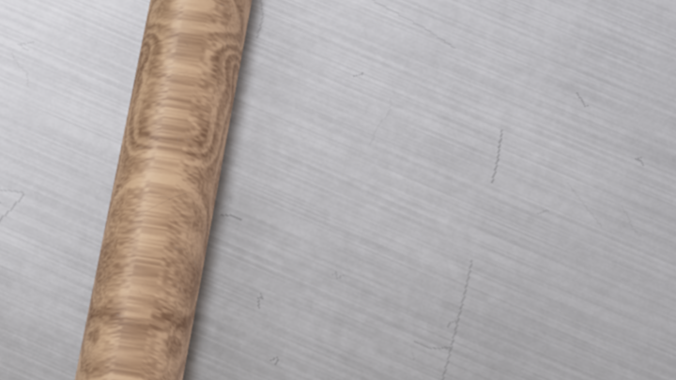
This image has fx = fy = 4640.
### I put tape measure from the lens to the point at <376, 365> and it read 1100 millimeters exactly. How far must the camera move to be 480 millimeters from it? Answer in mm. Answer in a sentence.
That comes to 620 millimeters.

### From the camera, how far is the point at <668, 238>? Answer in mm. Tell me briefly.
1128 millimeters from the camera.

